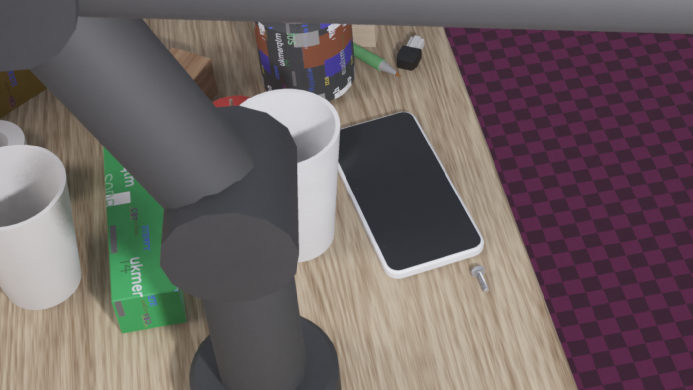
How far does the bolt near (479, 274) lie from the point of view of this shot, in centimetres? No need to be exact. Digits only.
86

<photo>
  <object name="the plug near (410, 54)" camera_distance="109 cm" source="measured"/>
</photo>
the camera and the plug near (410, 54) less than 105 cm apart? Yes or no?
no

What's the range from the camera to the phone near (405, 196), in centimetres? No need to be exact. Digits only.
98

